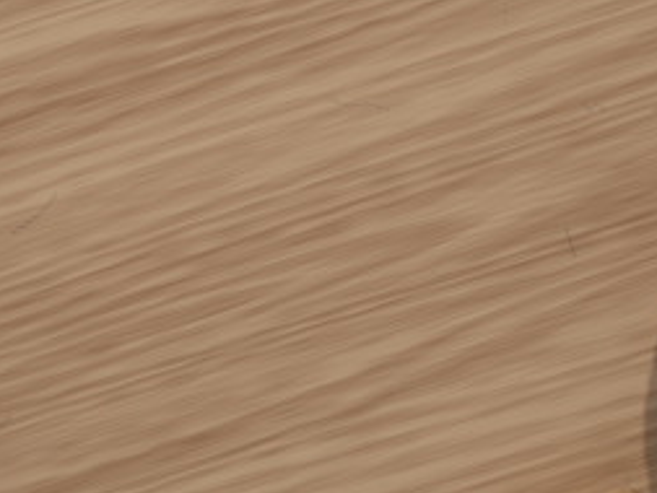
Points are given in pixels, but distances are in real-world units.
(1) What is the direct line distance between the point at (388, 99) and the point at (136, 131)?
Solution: Approx. 59 millimetres.
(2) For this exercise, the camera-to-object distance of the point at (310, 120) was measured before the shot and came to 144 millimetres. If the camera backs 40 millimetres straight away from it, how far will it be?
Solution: 184 millimetres.
